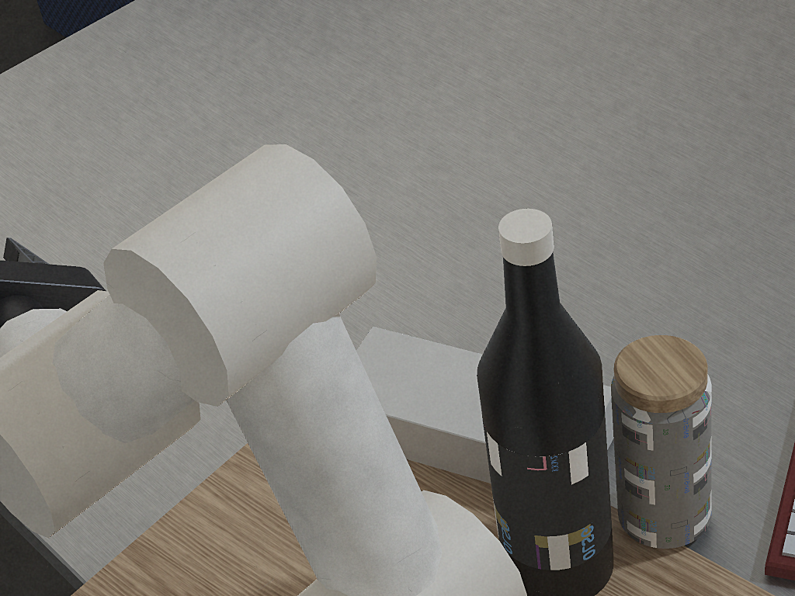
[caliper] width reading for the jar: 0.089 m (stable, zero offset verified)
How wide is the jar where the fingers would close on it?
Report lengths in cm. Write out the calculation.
Real size = 8.9 cm (as stated)
Answer: 8.9 cm
